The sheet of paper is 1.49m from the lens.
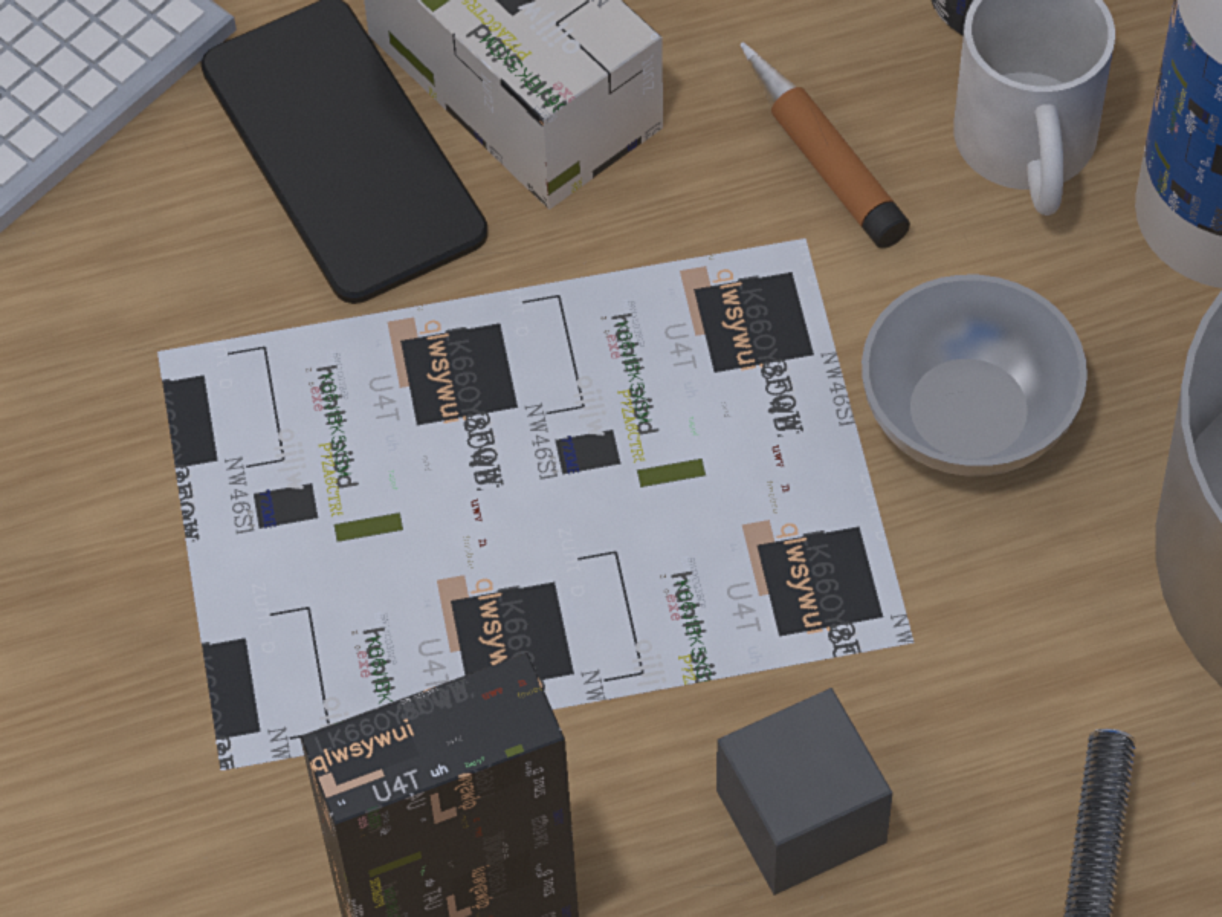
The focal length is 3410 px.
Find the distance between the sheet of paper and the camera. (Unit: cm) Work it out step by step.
Depth ≈ 149.0 cm (as stated)
No estimate is needed, so the answer is 149.0 cm.
